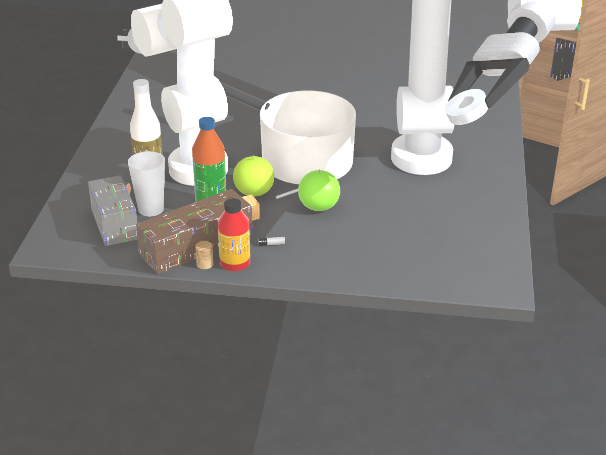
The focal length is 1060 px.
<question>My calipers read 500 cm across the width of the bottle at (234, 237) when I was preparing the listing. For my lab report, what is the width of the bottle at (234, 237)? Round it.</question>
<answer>About 6 cm, going by the photo. Is 500 cm a typo?</answer>
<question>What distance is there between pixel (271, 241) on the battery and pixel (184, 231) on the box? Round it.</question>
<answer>They're about 18 cm apart.</answer>
